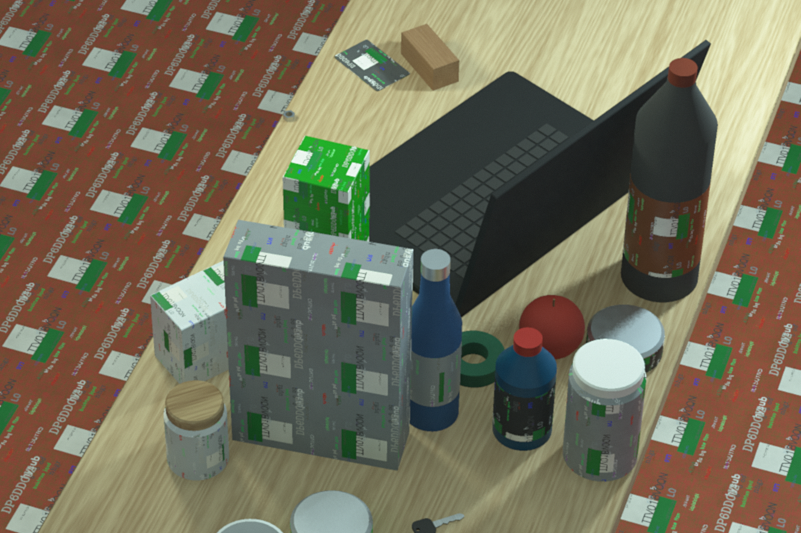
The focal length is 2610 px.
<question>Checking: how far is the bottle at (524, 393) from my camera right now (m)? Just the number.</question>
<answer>2.72</answer>
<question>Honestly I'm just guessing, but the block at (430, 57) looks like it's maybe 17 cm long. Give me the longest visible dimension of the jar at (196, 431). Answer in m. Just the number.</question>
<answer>0.11</answer>
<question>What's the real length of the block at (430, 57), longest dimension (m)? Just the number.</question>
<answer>0.09</answer>
